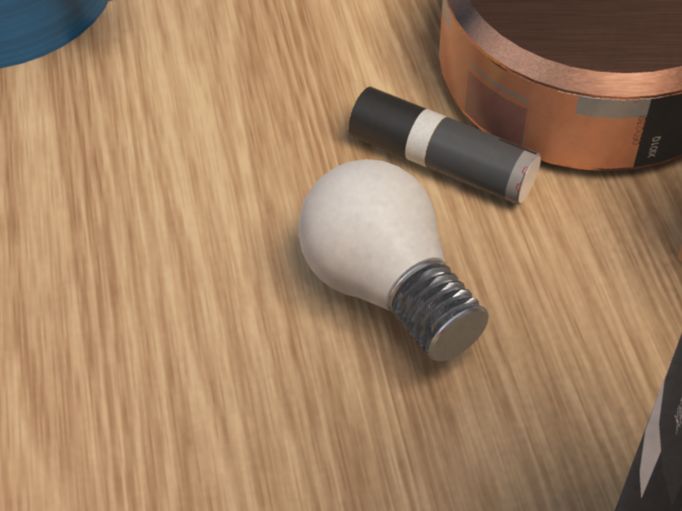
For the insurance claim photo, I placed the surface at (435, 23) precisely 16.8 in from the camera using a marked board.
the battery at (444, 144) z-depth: 14.5 in.
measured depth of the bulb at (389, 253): 12.7 in.
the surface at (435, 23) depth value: 16.8 in.
